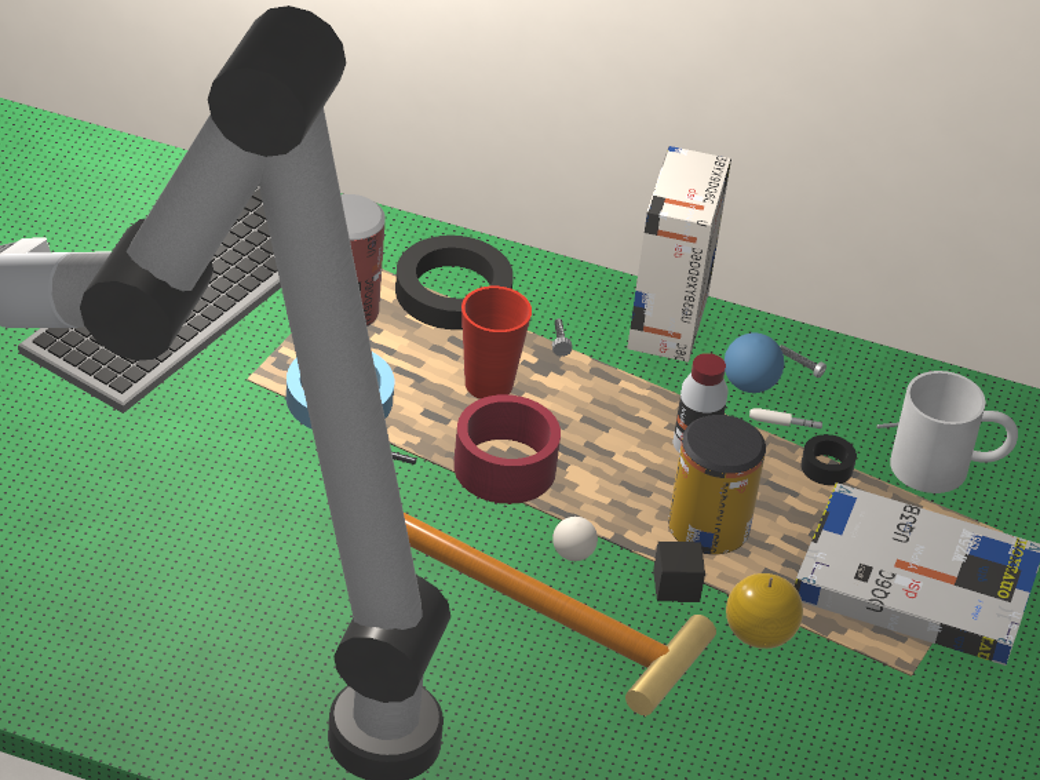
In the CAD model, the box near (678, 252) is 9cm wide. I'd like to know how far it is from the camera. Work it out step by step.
True span = 9.0 cm, as given
Endpoints: (642, 247), (714, 260)
Span in pixels = sqrt((714 - 642)^2 + (260 - 247)^2) = 73 px
Focal length ≈ 3000 px
Distance from the camera = focal length * true span / span in pixels = 3000 * 9.0 / 73 = 369.9 cm
